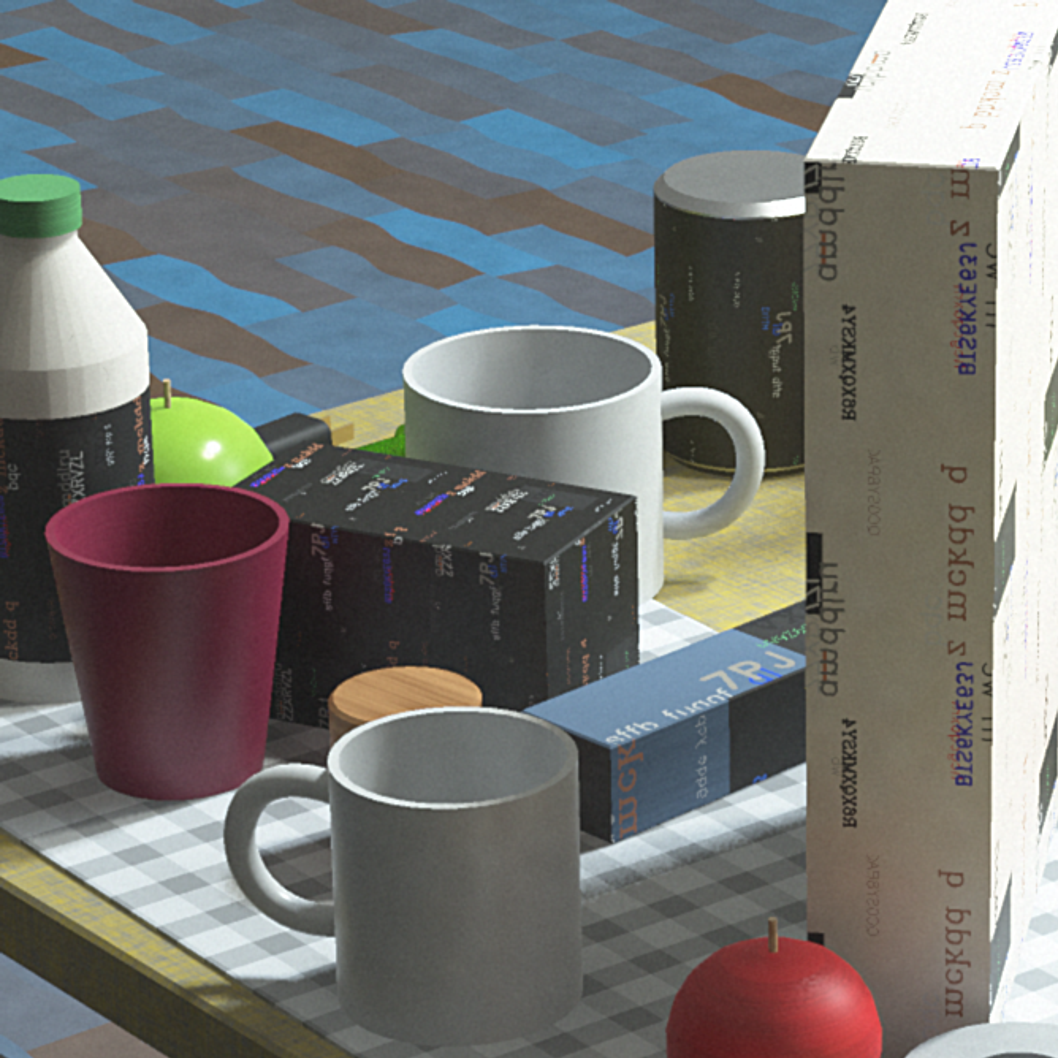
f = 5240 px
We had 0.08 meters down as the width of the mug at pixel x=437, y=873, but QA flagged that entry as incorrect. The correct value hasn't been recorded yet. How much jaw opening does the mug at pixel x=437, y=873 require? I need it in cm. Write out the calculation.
Depth ≈ 157.4 cm
Opposite edges: (235, 881), (581, 873)
Span in pixels = sqrt((581 - 235)^2 + (881 - 873)^2) = 346 px
Physical span = depth * span in pixels / focal length = 157.4 * 346 / 5240 = 10.4 cm
